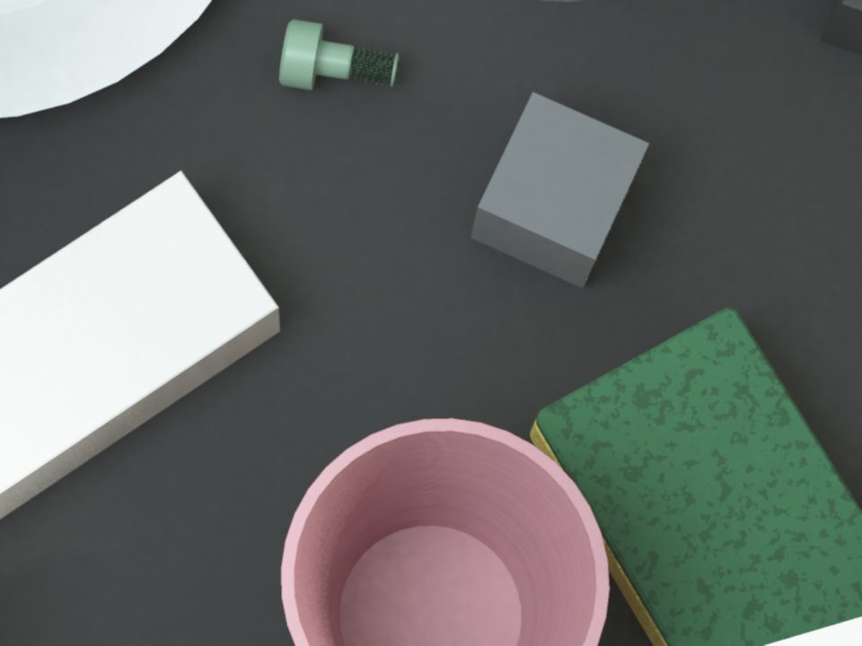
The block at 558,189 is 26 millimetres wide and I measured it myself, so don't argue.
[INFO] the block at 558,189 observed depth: 473 millimetres
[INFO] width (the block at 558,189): 26 millimetres
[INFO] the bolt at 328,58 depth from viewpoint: 493 millimetres
